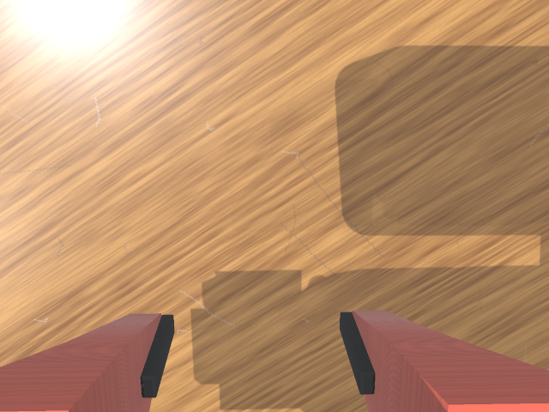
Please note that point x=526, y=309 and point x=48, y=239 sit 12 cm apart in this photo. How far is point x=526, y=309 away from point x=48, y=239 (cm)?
12
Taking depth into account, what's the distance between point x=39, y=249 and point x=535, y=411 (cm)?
11.2
